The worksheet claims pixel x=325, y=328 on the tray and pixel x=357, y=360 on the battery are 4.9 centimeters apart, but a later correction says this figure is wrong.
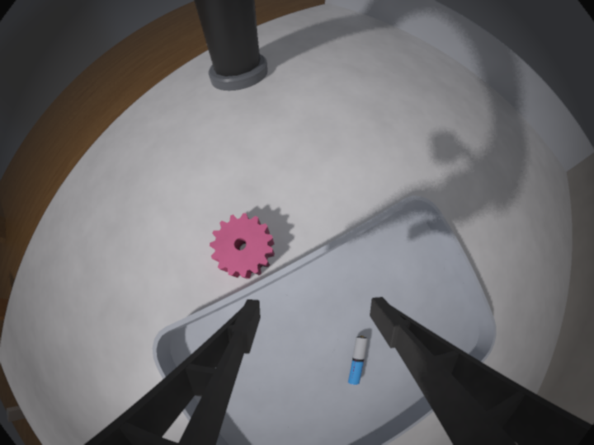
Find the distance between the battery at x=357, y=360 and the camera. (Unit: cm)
15.8
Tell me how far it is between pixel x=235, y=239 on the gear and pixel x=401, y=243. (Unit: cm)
15.5
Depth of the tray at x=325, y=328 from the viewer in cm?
17.6
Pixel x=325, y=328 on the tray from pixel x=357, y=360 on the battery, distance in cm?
4.1
